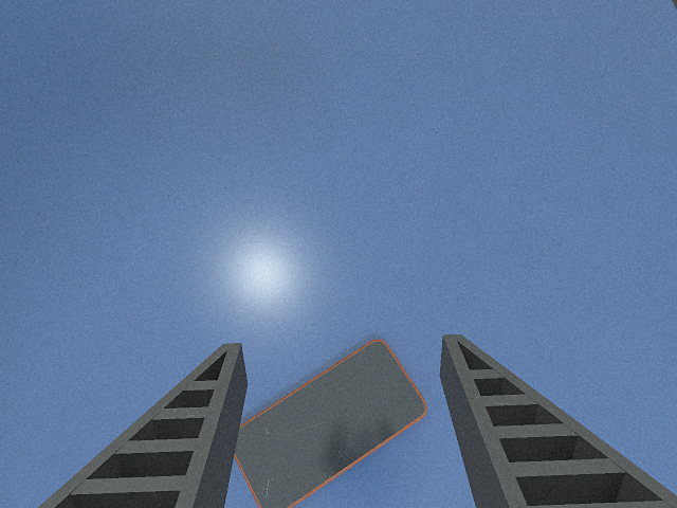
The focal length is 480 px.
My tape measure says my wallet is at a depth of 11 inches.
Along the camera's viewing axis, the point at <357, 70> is 20 inches out.
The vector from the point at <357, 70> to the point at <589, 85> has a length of 9 inches.
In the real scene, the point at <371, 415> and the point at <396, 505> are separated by 3 inches, point to point.
